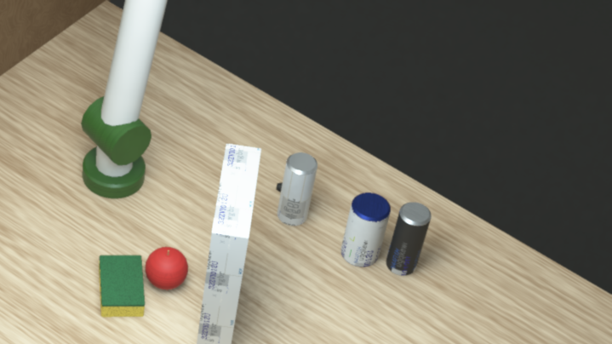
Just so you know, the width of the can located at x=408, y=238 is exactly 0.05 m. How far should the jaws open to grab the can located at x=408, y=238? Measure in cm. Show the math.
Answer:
Actual size ≈ 5.0 cm (your figure)
No estimate is needed, so the answer is 5.0 cm.
